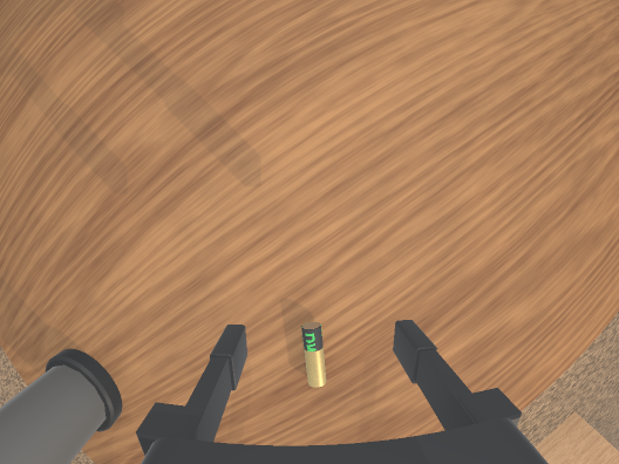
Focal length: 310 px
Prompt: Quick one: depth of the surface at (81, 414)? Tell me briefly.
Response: The camera is 175 mm from the surface at (81, 414).

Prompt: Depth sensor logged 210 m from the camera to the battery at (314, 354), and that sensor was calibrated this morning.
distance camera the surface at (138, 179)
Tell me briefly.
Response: 208 mm, roughly.

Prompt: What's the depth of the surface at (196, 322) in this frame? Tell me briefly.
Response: About 221 mm.

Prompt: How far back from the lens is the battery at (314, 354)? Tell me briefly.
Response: It looks closer to 210 mm, so I'd double-check that 210 m.

